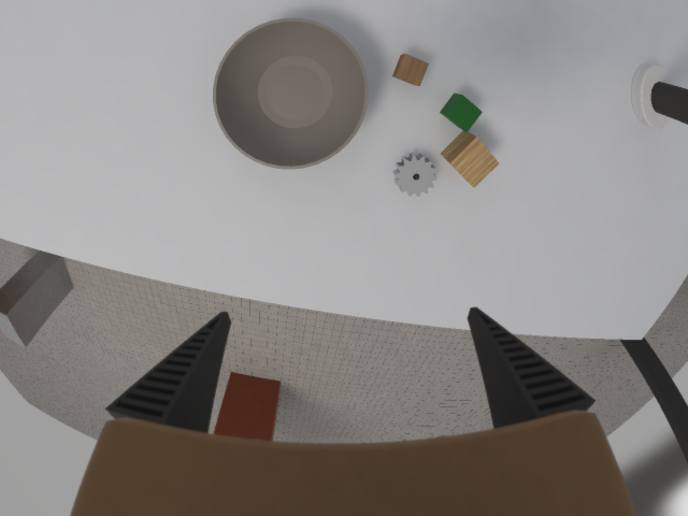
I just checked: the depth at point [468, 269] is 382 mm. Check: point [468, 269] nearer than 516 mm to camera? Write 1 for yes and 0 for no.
1
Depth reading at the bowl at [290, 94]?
It's 265 mm away.
